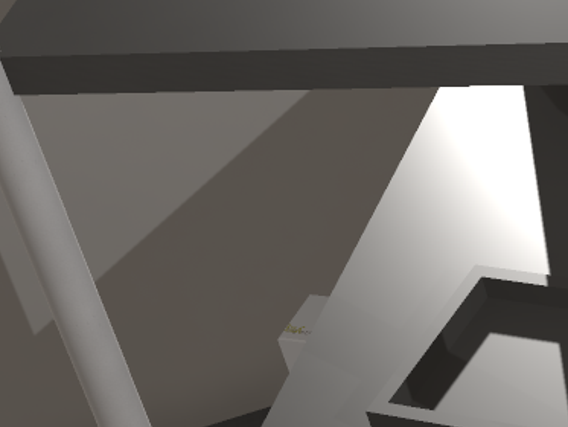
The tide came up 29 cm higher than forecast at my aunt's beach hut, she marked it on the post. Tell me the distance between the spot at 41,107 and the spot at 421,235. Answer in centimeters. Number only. 34
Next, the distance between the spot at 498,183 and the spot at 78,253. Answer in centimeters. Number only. 32
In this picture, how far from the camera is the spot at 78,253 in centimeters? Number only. 122
